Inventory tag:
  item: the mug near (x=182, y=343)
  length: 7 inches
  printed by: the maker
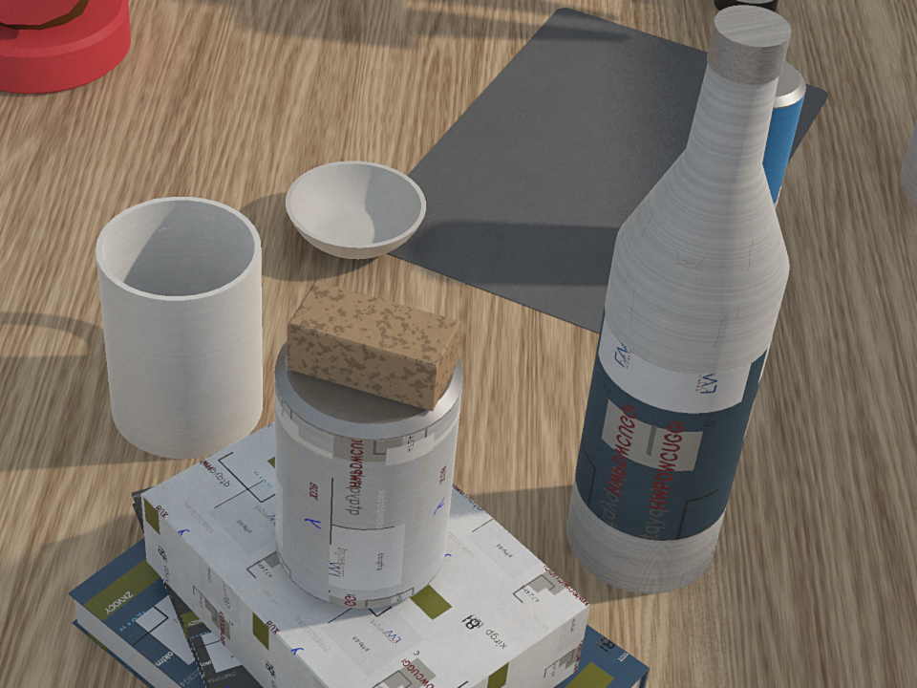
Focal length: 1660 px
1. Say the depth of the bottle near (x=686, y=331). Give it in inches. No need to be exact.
approximately 37 inches
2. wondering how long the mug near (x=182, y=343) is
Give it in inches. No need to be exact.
7 inches
